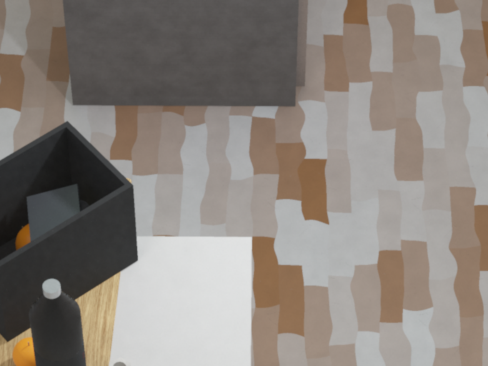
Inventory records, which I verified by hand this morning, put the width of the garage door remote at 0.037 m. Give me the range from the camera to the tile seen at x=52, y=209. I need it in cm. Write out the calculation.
Real size ≈ 9.9 cm
Opposite edges: (29, 219), (80, 205)
Size in pixels = √((80 − 29)² + (219 − 205)²) = 53 px
Focal length ≈ 2020 px
Distance from the camera = focal length × real size / size in pixels = 2020 × 9.9 / 53 = 377.3 cm
